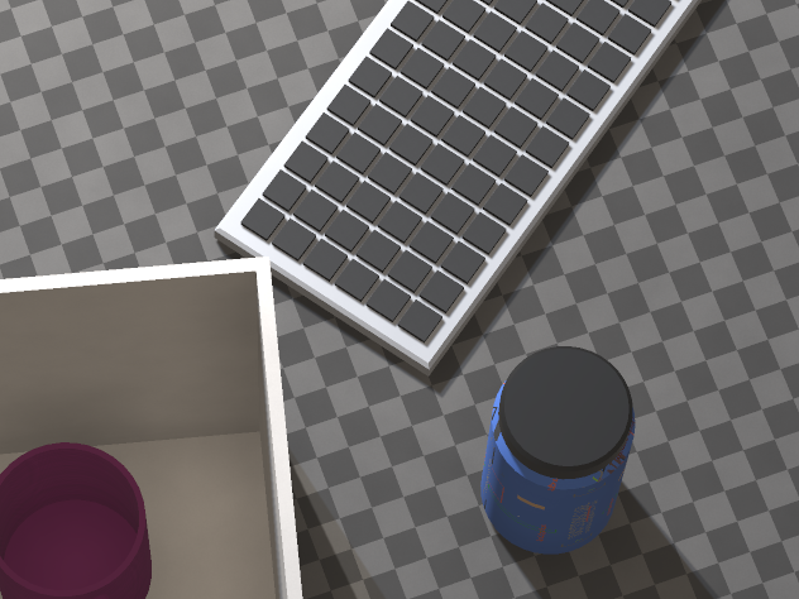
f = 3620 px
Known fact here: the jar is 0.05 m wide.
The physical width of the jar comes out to 0.05 m.
